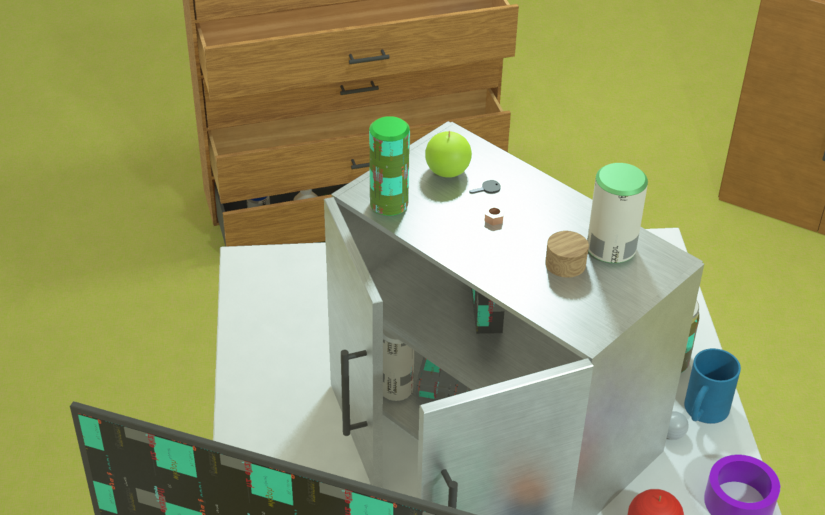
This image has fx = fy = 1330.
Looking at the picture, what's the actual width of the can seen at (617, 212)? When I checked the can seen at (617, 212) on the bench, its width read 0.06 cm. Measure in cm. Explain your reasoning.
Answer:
0.06 cm can't be right, so I'll go by the picture.
Distance ≈ 170.5 cm
Edge pixels: (591, 208), (641, 217)
Apparent span = sqrt((641 - 591)^2 + (217 - 208)^2) = 51 px
Real span = distance * apparent span / focal length = 170.5 * 51 / 1330 = 6.5 cm
